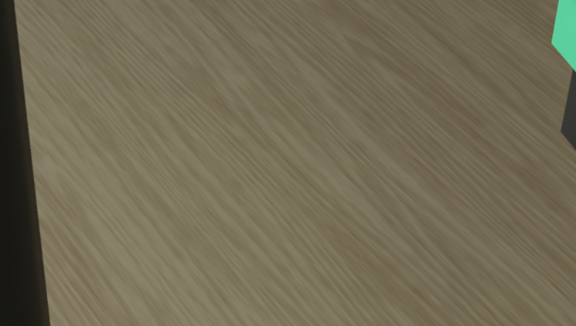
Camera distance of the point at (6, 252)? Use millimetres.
327 millimeters
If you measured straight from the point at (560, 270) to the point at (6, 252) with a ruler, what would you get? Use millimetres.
1642 millimeters
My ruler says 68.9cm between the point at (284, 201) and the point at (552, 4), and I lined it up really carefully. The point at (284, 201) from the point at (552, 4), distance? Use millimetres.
689 millimeters
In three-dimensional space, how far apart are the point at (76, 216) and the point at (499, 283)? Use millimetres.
615 millimeters
